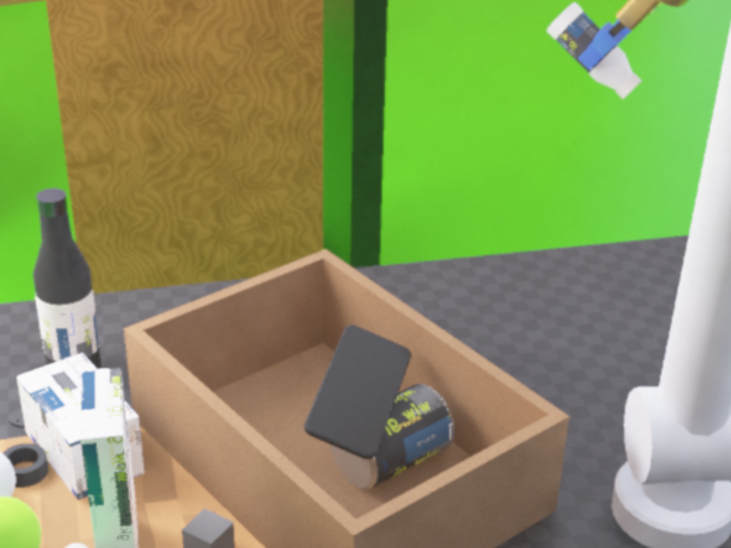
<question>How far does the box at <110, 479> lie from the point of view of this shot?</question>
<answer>Around 1086 millimetres.</answer>
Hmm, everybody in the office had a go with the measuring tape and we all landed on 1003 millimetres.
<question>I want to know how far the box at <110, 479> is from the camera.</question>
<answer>It's 1003 millimetres away.</answer>
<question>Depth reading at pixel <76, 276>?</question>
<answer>1244 millimetres from the camera.</answer>
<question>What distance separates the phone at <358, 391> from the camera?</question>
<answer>It's 1171 millimetres away.</answer>
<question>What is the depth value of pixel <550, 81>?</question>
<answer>It's 3790 millimetres away.</answer>
